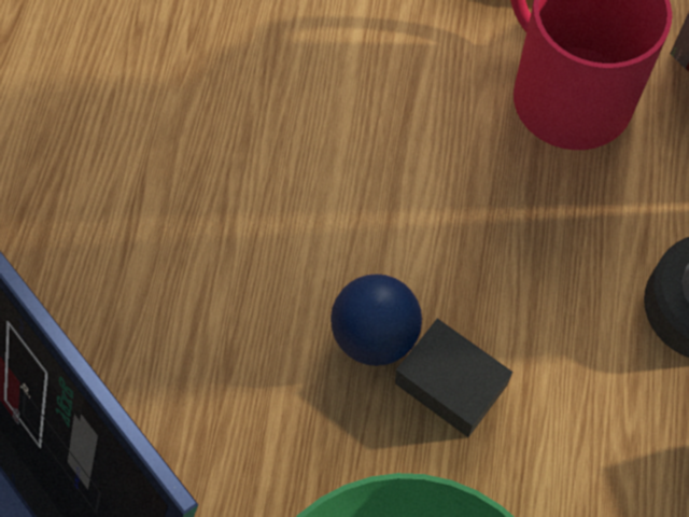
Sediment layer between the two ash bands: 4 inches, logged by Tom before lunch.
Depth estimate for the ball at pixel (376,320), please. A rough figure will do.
25 inches.
